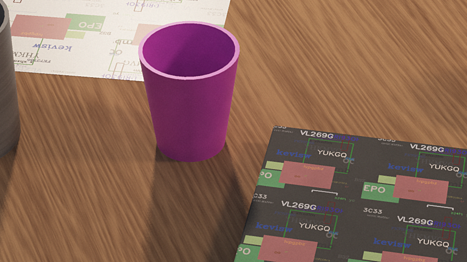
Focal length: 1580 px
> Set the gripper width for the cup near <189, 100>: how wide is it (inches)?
2.4 in, roughly.
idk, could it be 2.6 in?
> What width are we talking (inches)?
Around 2.4 in across.
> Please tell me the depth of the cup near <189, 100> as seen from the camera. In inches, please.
Roughly 42.5 in.
